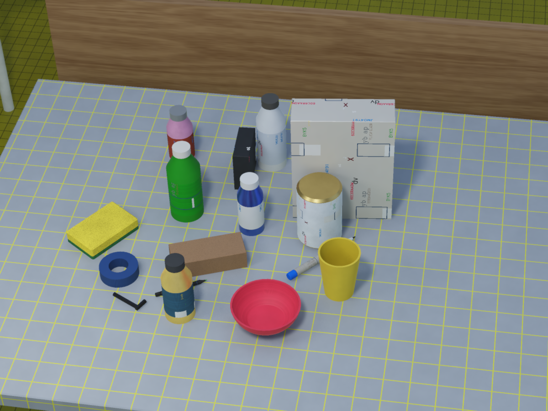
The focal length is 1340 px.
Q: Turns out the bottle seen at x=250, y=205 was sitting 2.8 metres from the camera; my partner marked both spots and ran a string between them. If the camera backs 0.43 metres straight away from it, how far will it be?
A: 3.23 metres.
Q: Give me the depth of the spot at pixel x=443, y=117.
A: 3.14 metres.
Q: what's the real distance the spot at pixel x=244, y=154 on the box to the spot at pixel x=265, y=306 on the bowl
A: 0.38 metres.
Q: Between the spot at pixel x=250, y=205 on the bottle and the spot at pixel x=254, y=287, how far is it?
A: 0.19 metres.
